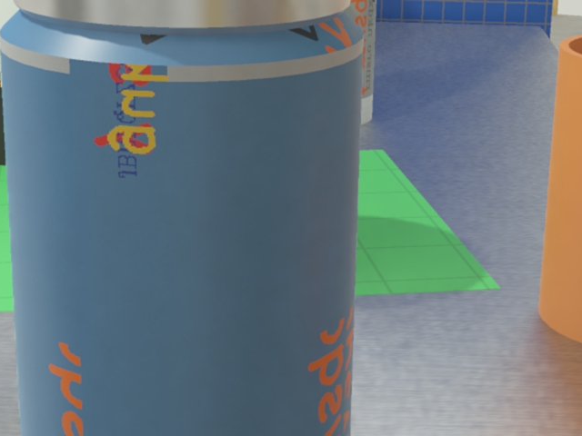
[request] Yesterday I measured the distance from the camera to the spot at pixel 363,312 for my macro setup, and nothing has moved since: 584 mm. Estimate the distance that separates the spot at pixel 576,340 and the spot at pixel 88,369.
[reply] 275 mm
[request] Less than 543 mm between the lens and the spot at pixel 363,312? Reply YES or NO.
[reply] NO
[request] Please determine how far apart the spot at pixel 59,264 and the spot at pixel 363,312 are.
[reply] 263 mm
